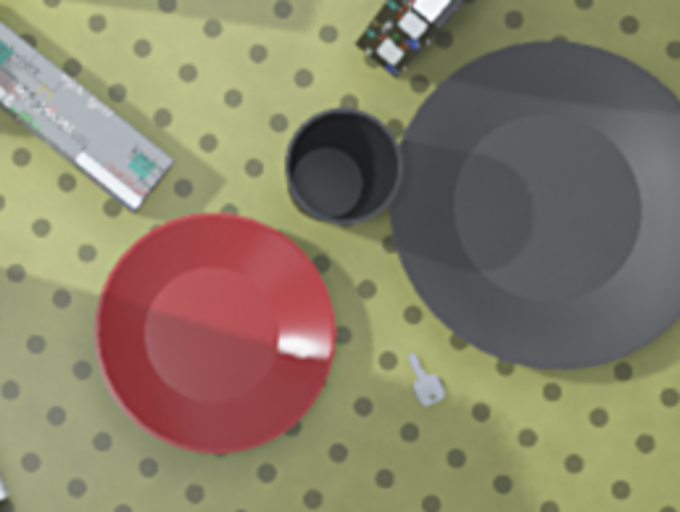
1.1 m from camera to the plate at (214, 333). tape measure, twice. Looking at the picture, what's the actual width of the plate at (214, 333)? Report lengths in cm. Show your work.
Distance = 110.0 cm, as given
Endpoints: (96, 332), (333, 332)
Span in the image = 333 - 96 = 237 px
Focal length ≈ 2140 px
Real span = distance * span in the image / focal length = 110.0 * 237 / 2140 = 12.2 cm
